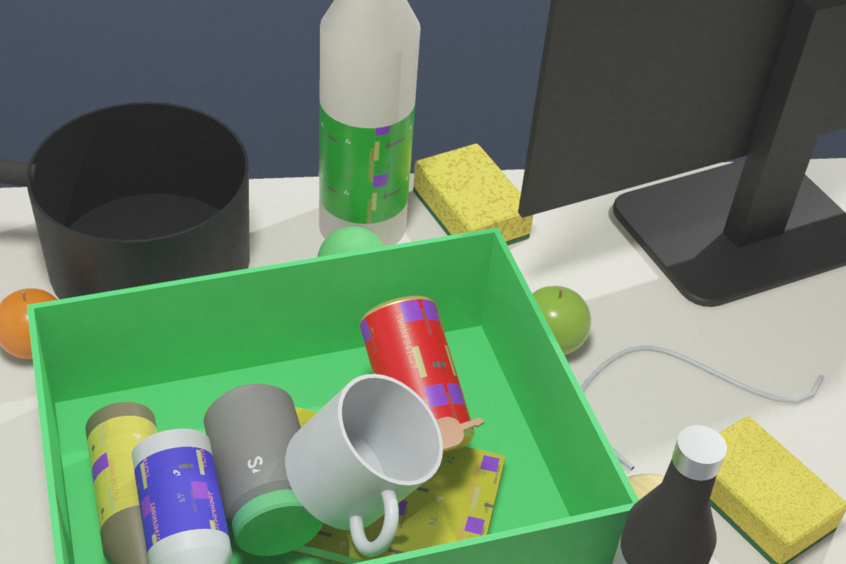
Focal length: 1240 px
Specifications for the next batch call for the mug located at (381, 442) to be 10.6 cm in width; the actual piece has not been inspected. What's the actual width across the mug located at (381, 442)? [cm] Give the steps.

Depth ≈ 91.3 cm
Edge pixels: (318, 519), (417, 394)
Size in the image = √((417 − 318)² + (519 − 394)²) = 159 px
True size = depth × size in the image / focal length = 91.3 × 159 / 1240 = 11.7 cm
